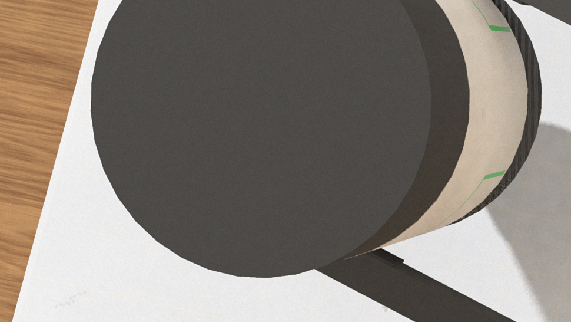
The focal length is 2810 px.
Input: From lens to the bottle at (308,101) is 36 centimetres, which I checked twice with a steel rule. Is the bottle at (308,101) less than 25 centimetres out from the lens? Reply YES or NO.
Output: NO.
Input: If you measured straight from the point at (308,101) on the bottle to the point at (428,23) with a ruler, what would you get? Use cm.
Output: About 2 centimetres.
